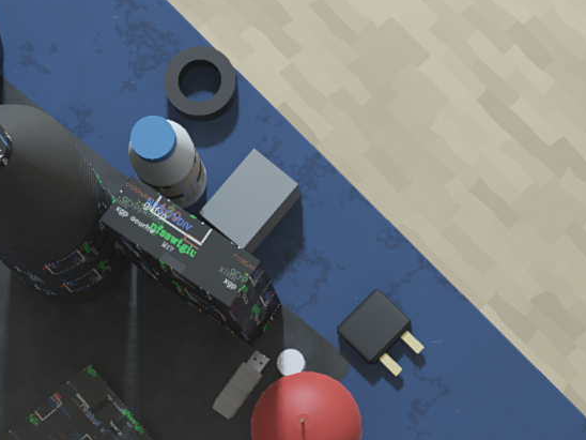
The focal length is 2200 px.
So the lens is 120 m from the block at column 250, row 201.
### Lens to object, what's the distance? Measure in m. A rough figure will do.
120 m can't be right. It looks like about 1.6 m.

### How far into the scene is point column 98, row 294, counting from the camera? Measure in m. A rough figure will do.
Around 1.6 m.

